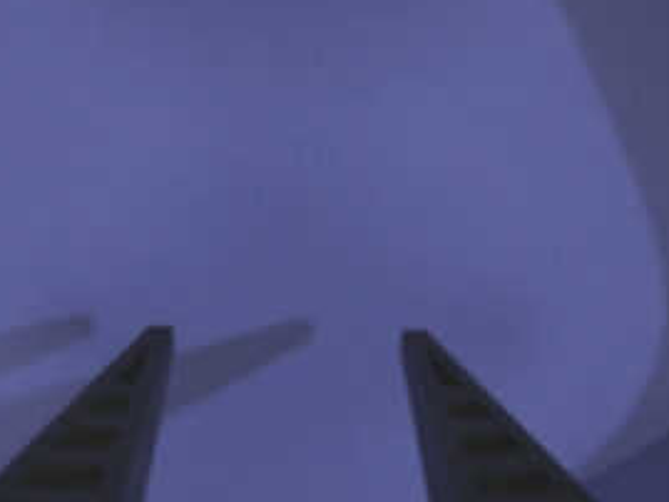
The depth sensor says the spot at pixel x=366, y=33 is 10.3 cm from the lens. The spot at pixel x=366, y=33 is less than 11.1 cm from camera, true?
yep
